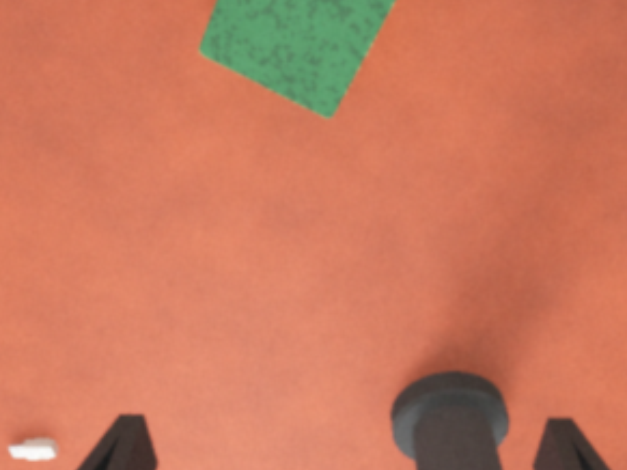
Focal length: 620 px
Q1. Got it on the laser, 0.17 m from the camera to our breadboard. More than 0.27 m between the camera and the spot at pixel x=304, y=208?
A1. yep

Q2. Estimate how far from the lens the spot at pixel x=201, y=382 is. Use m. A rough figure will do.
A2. 0.46 m

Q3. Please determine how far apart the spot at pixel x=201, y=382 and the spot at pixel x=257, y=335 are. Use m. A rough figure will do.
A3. 0.06 m

